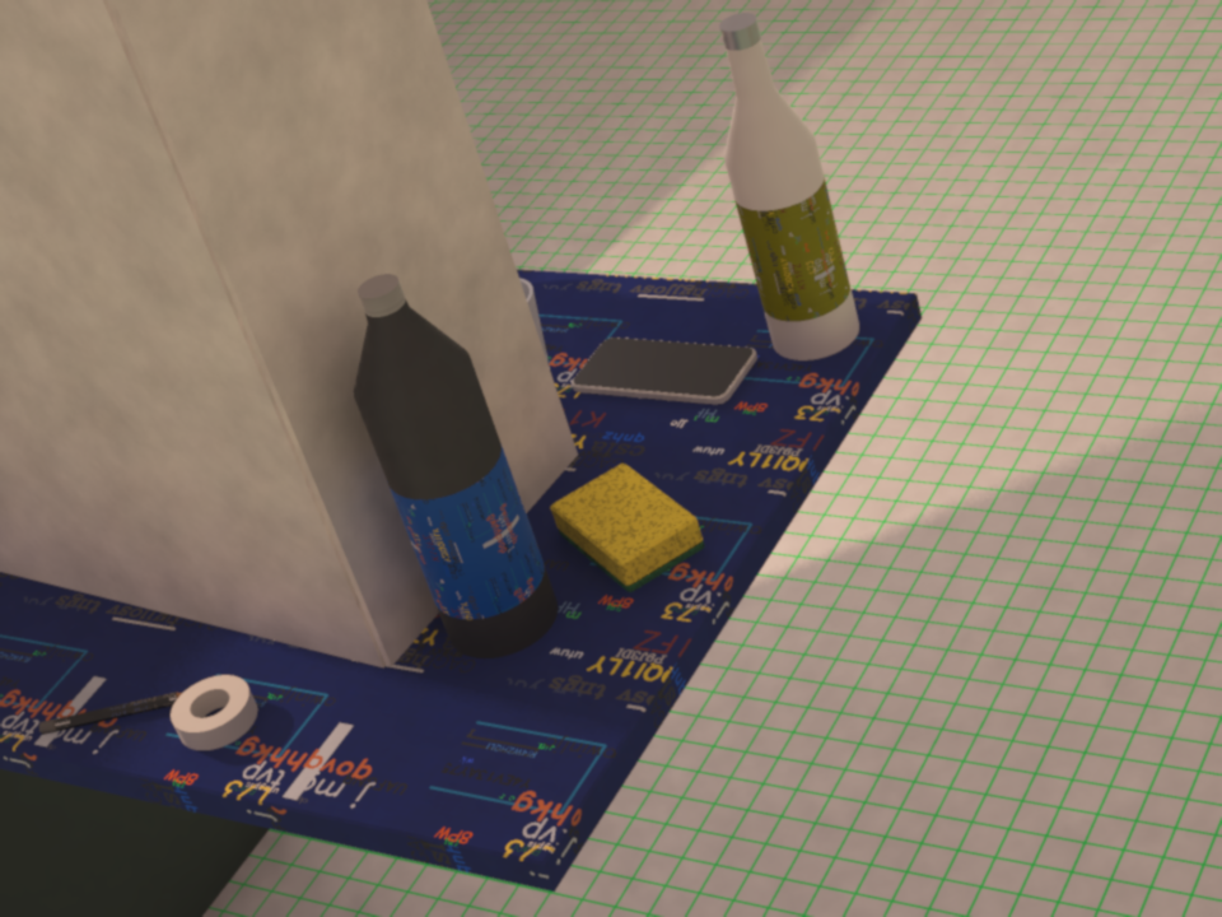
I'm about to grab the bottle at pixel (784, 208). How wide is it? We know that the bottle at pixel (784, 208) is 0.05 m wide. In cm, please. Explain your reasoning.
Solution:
Actual span ≈ 5.0 cm, as given
No estimate is needed, so the answer is 5.0 cm.
